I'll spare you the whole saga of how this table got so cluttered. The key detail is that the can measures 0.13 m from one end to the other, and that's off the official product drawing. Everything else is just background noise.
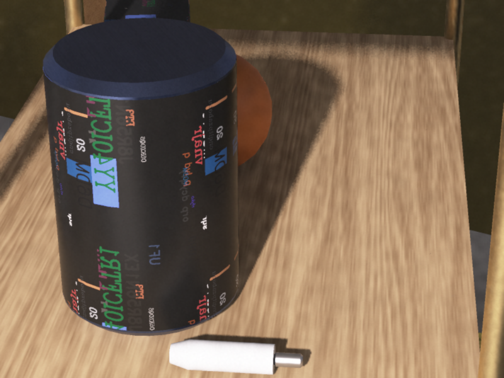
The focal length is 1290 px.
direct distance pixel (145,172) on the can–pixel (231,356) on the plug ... 0.08 m
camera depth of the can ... 0.49 m
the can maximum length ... 0.13 m
